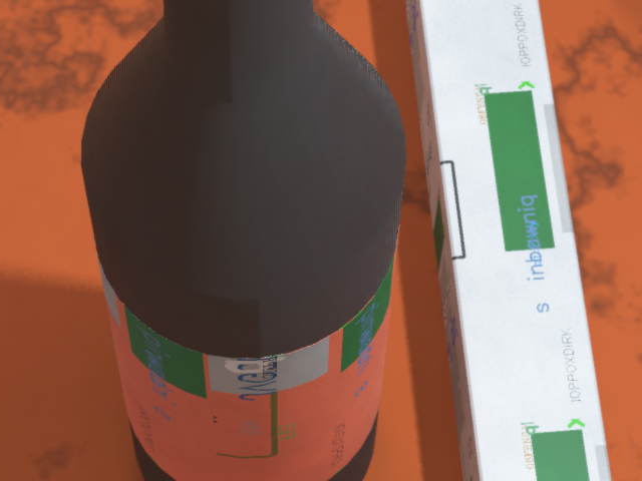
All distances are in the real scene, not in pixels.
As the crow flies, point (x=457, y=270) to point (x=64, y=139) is 15 cm.
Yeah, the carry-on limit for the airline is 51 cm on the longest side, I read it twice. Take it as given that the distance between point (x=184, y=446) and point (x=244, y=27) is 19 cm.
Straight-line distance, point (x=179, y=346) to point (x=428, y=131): 19 cm.
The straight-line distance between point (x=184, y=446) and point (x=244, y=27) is 19 cm.
